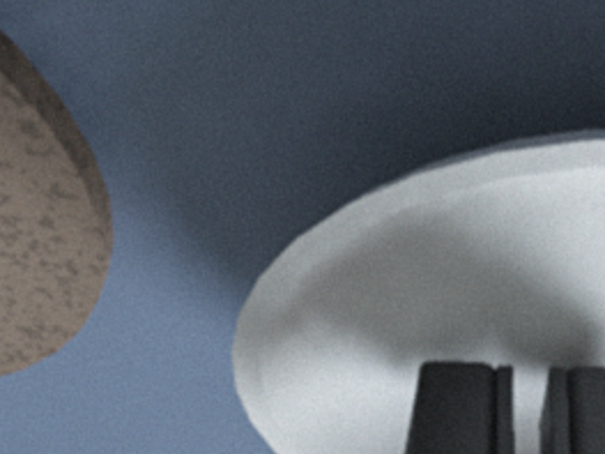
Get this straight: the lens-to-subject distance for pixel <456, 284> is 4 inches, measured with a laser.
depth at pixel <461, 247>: 3.8 inches
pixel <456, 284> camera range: 4 inches
